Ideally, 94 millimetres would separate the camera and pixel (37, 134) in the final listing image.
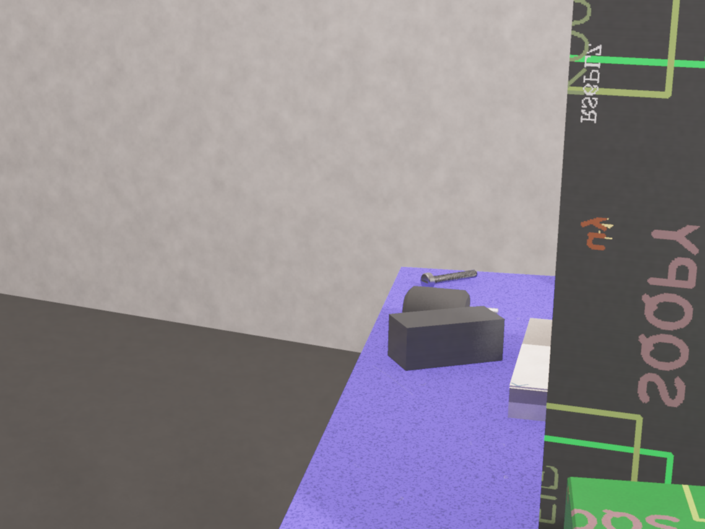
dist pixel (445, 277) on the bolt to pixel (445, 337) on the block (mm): 166
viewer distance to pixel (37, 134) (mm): 3765
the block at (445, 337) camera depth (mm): 668
